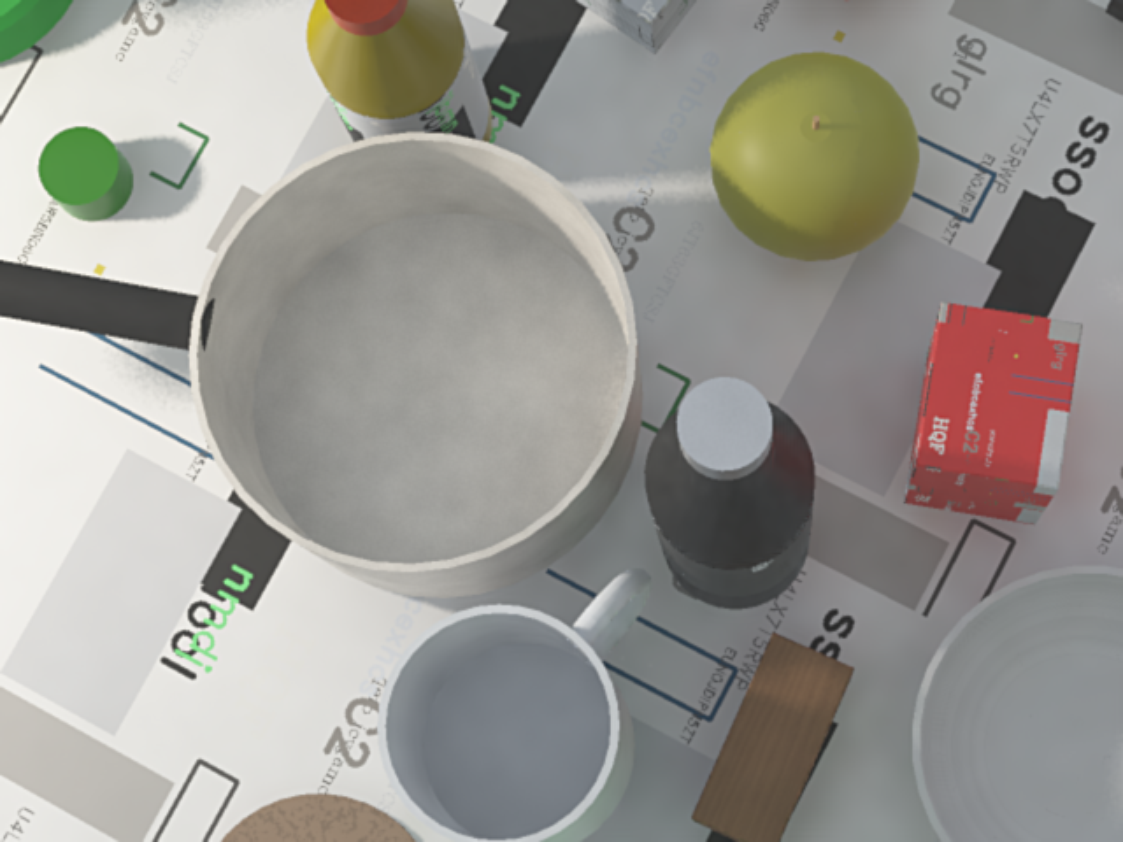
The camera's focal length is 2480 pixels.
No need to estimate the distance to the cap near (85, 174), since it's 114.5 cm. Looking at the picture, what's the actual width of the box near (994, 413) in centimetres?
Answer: 6.1 cm wide.
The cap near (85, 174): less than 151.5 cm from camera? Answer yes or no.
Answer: Yes
